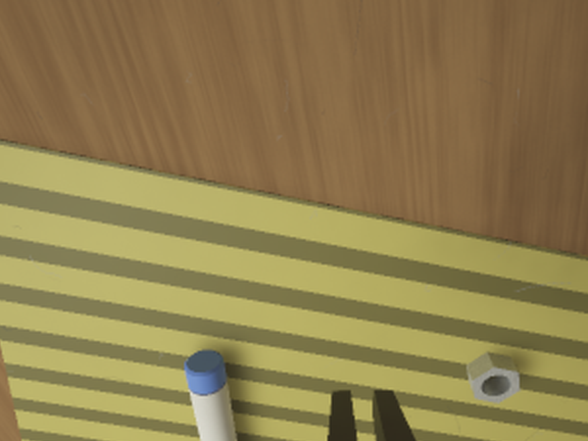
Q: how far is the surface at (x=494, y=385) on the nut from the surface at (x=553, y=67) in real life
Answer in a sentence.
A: Going straight from the surface at (x=494, y=385) on the nut to the surface at (x=553, y=67) covers 0.109 m.
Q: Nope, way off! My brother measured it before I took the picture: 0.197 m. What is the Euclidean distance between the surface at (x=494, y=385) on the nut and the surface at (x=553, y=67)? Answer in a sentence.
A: A straight line from the surface at (x=494, y=385) on the nut to the surface at (x=553, y=67) would be 0.197 m long.
